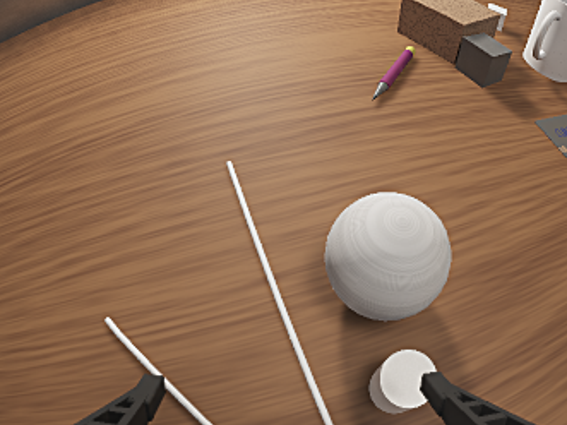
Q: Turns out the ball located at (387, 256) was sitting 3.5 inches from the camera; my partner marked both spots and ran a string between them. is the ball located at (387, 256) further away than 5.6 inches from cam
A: No
